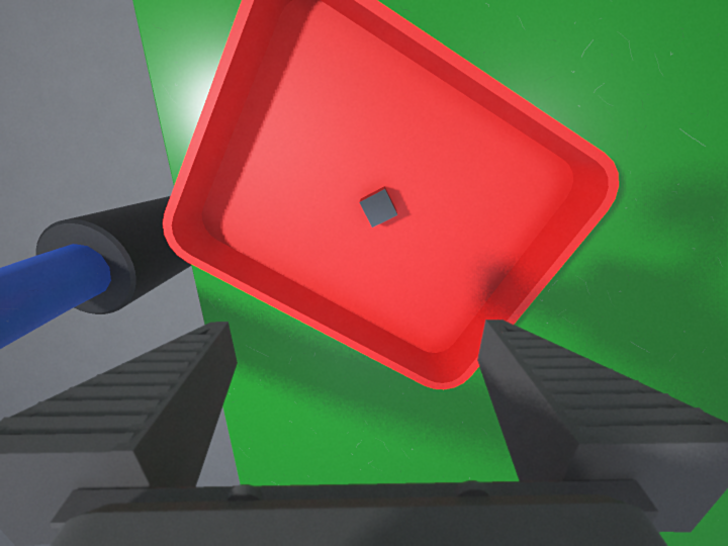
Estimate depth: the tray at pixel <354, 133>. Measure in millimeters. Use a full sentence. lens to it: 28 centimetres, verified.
The depth of the tray at pixel <354, 133> is 280 millimetres.
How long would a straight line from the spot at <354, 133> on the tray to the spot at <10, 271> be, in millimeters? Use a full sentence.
From the spot at <354, 133> on the tray to the spot at <10, 271> it is 264 millimetres.
